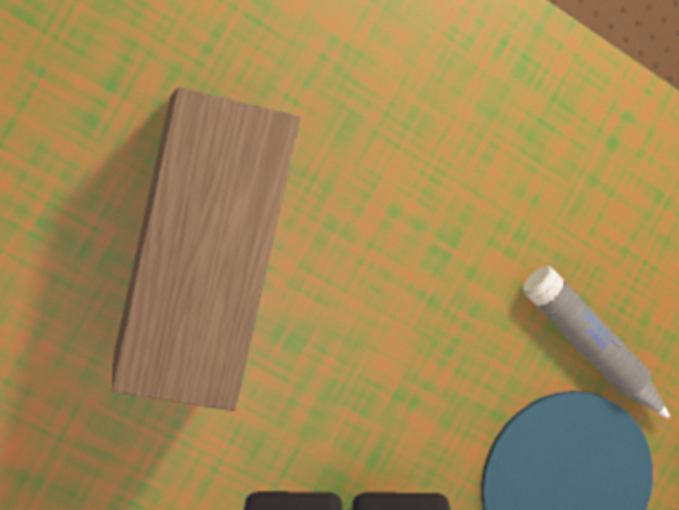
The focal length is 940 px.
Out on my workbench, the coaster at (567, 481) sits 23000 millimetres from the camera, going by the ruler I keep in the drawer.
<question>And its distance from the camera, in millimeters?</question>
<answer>I think there's been a mix-up: it looks like 471 millimetres, not 23000 millimetres.</answer>
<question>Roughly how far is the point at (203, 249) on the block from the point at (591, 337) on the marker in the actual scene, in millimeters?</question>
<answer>199 millimetres</answer>
